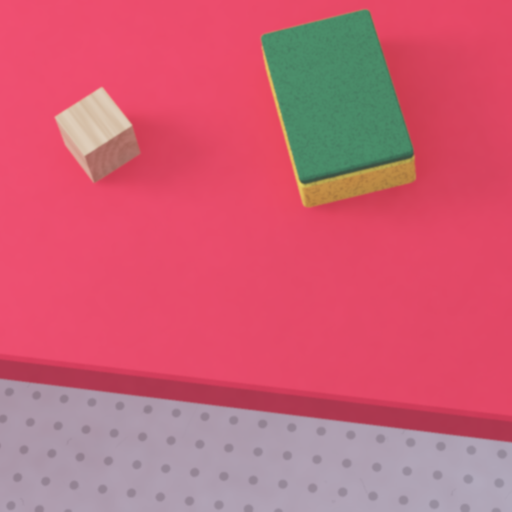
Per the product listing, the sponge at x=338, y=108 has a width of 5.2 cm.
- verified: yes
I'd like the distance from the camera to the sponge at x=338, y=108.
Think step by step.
True size ≈ 5.2 cm (given)
Edge pixels: (281, 123), (395, 92)
Size in pixels = sqrt((395 - 281)^2 + (123 - 92)^2) = 118 px
Focal length ≈ 1900 px
Distance = focal length * true size / size in pixels = 1900 * 5.2 / 118 = 83.7 cm
